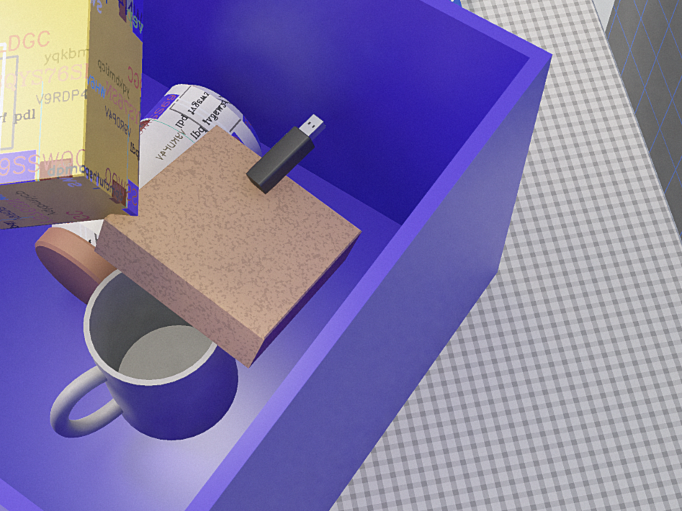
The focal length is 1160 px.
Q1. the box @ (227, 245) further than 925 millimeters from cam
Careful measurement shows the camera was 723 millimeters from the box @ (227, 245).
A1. no

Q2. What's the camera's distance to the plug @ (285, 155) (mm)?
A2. The depth is 749 millimeters.

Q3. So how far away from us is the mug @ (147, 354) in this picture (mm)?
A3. It's 832 millimeters away.

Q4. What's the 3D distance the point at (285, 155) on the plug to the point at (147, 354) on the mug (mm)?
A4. 191 millimeters

